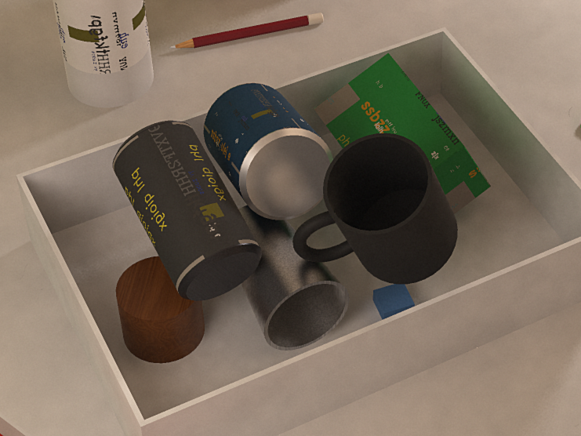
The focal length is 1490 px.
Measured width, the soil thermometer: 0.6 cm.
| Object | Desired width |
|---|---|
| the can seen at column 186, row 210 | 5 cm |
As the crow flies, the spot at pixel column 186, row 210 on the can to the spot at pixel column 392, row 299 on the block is 18.2 cm.
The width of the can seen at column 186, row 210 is 6.4 cm.
